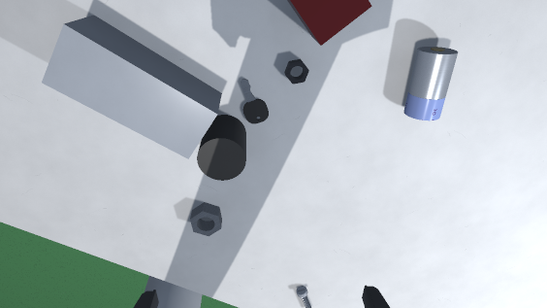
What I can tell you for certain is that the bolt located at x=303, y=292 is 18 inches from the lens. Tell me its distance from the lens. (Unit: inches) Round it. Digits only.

18

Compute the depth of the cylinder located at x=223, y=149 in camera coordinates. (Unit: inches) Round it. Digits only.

12

